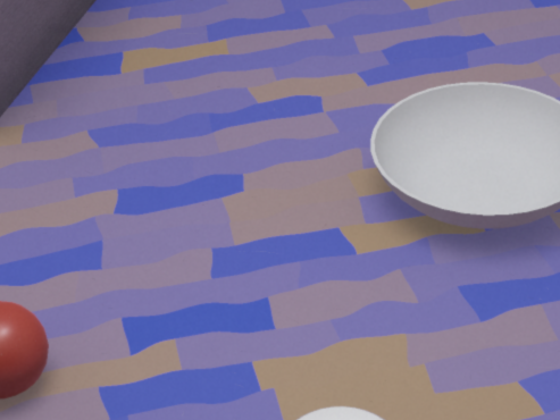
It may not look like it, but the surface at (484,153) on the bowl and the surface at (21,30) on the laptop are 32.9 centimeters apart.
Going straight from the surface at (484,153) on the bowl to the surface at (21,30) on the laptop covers 32.9 centimeters.
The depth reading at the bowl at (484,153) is 78.1 centimeters.
